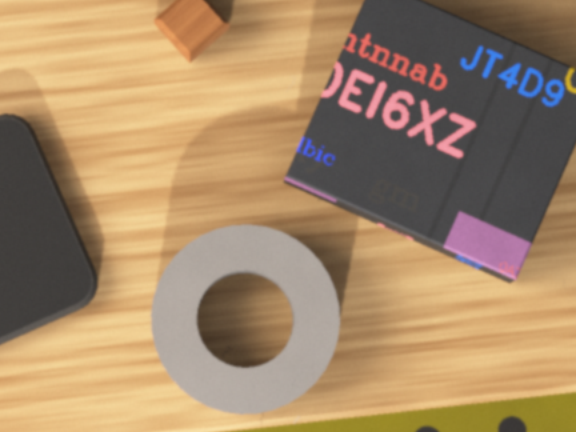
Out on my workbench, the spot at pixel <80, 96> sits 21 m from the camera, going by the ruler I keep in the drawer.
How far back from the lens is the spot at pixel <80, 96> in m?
It looks closer to 1.33 m, so I'd double-check that 21 m.
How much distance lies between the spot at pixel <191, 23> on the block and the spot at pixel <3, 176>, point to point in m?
0.08 m
